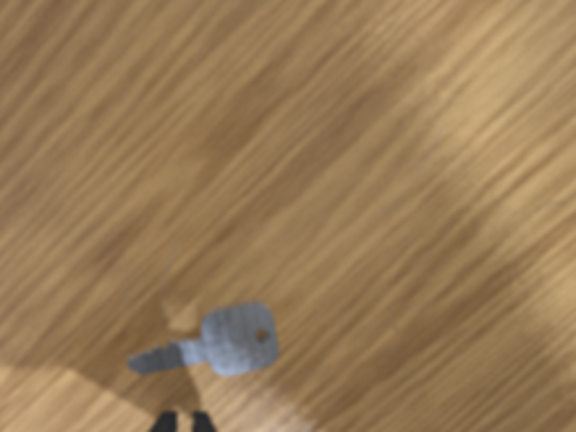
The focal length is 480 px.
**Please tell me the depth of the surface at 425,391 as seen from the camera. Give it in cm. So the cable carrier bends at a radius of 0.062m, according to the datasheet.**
about 14.3 centimeters

